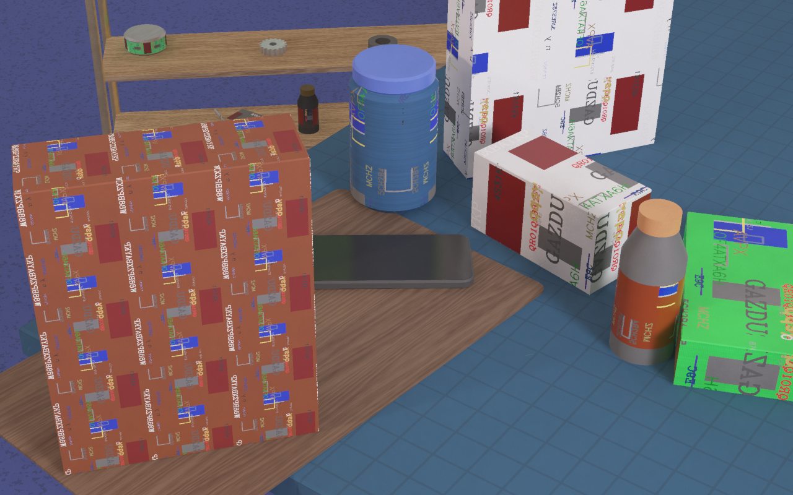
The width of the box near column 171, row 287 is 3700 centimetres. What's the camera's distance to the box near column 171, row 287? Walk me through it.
3700 centimetres can't be right, so I'll go by the picture.
Actual size ≈ 16.9 cm
Endpoints: (34, 310), (313, 278)
Size in pixels = √((313 − 34)² + (310 − 278)²) = 281 px
Focal length ≈ 1290 px
Depth = focal length × actual size / size in pixels = 1290 × 16.9 / 281 = 77.6 cm
